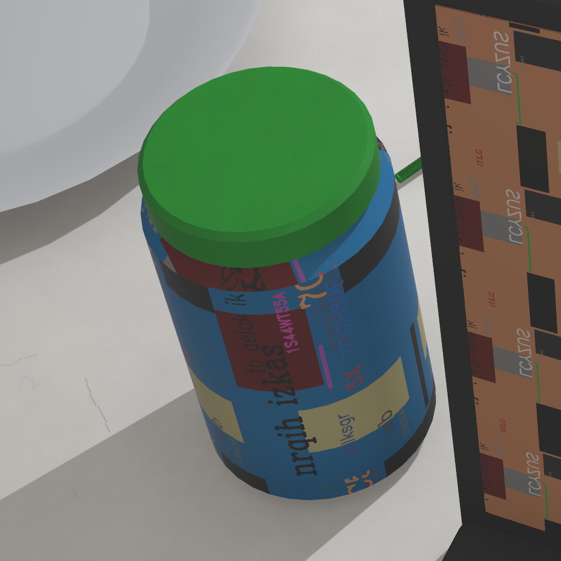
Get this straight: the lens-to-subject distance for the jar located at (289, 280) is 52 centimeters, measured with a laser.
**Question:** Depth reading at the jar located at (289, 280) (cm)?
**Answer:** 52 cm

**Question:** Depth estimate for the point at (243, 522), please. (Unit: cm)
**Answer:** 59 cm

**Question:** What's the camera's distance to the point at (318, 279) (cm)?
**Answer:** 52.1 cm

